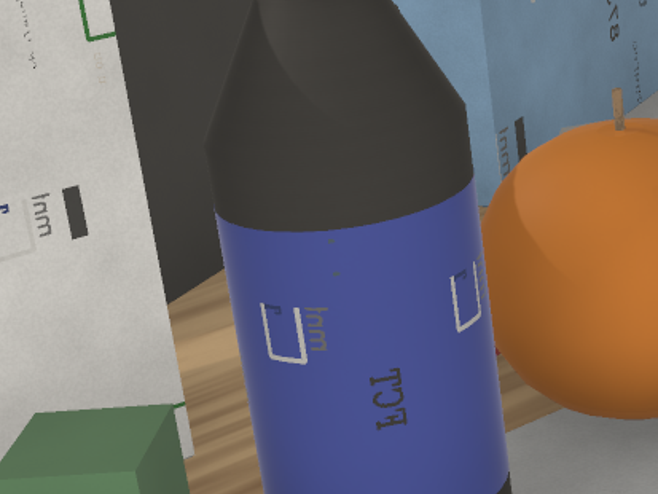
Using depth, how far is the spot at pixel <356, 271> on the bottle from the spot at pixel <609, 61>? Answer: 35 centimeters.
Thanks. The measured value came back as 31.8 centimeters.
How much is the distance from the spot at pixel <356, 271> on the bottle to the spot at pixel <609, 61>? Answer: 31.8 centimeters.
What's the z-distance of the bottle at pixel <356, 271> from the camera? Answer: 31.7 centimeters.
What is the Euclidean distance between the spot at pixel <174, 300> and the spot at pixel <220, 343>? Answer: 4.1 centimeters.
